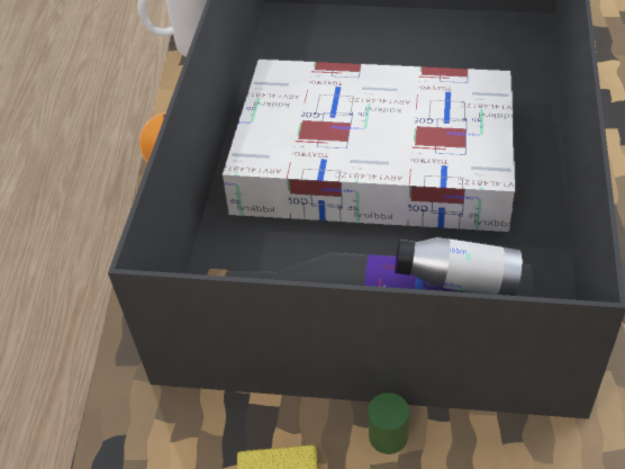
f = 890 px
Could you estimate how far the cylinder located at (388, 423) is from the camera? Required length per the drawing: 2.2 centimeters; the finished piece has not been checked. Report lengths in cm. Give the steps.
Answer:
True span ≈ 5.4 cm
Edges: (388, 393), (388, 453)
Span in pixels = 453 − 393 = 60 px
Depth = focal length × true span ÷ span in pixels = 890 × 5.4 ÷ 60 = 80.1 cm
